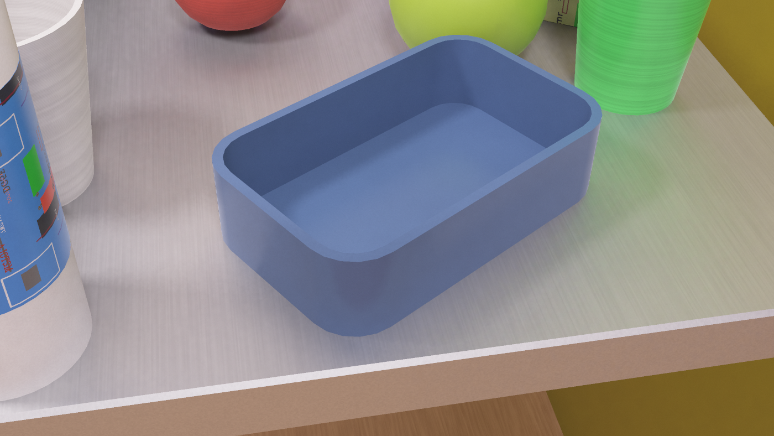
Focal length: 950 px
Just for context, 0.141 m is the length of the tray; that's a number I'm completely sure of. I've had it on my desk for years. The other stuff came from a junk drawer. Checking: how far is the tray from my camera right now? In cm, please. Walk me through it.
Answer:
Physical size ≈ 14.1 cm (your figure)
Edges: (243, 261), (593, 97)
Apparent size = sqrt((593 - 243)^2 + (261 - 97)^2) = 387 px
Distance from the camera = focal length * physical size / apparent size = 950 * 14.1 / 387 = 34.6 cm
